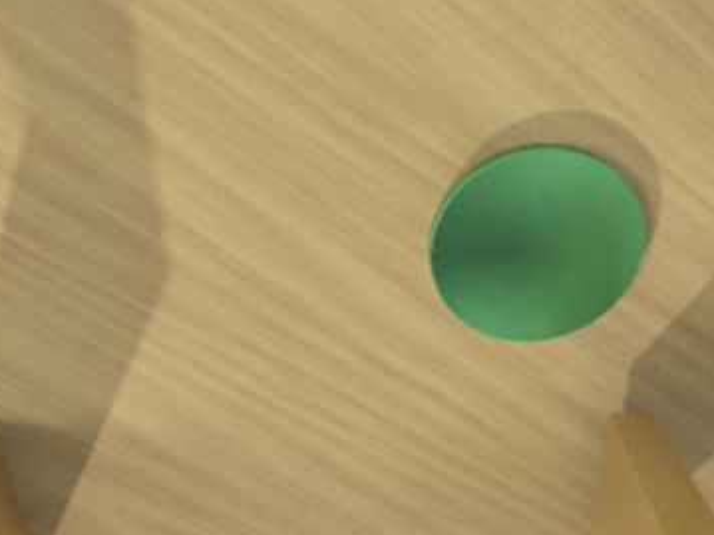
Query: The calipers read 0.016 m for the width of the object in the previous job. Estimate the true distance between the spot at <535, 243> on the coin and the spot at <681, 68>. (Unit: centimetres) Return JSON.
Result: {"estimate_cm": 2}
